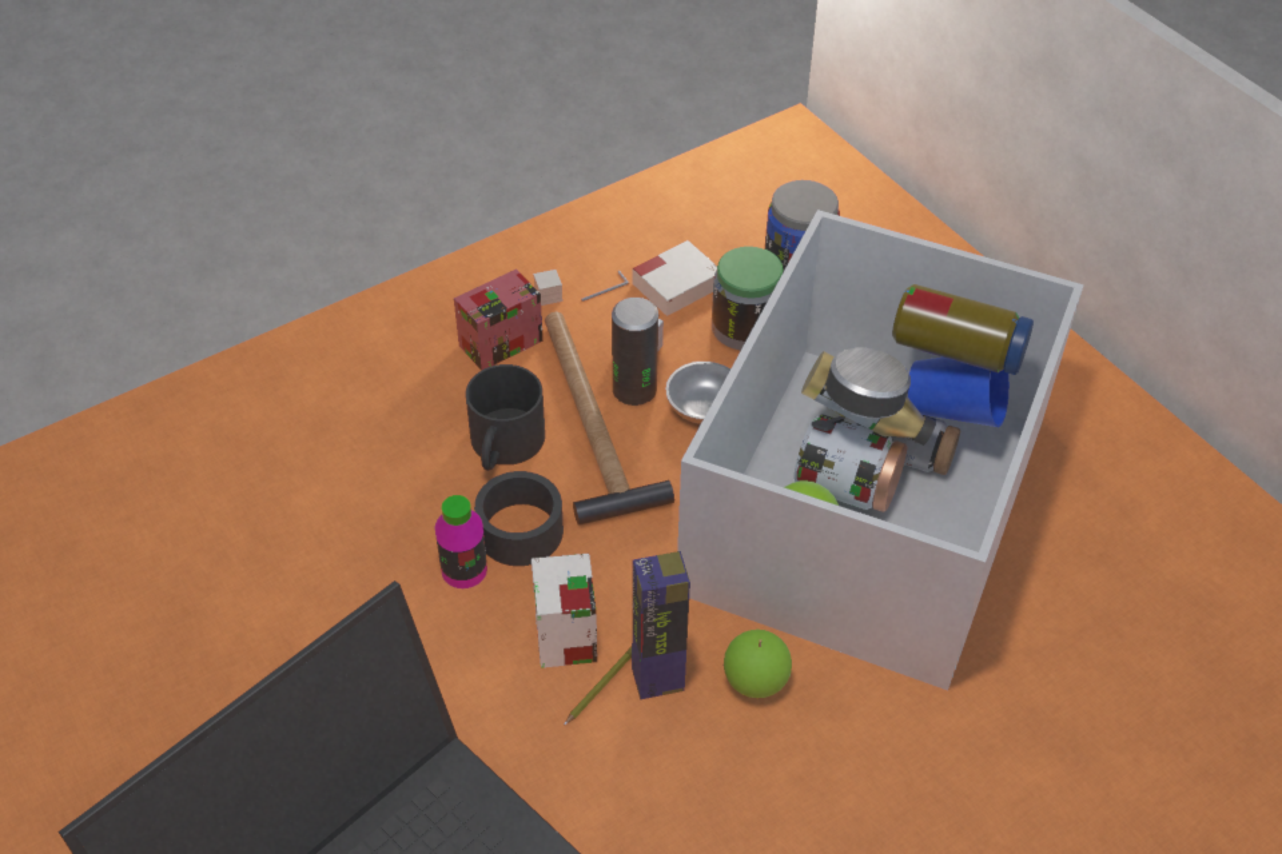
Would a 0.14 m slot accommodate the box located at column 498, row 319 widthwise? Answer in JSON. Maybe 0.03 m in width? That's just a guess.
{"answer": true}
